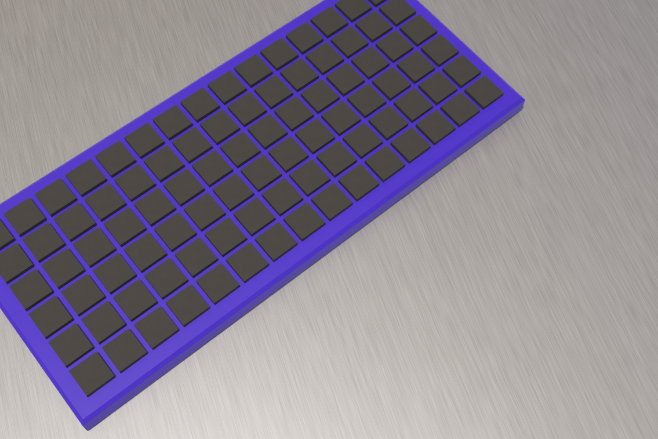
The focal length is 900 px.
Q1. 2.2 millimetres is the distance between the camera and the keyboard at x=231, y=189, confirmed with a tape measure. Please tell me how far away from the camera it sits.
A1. About 486 millimetres, going by the photo. Is 2.2 millimetres a typo?

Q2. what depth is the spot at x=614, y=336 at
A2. 471 millimetres.

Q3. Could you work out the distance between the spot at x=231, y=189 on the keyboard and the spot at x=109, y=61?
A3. 126 millimetres.

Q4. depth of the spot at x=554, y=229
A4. 498 millimetres.

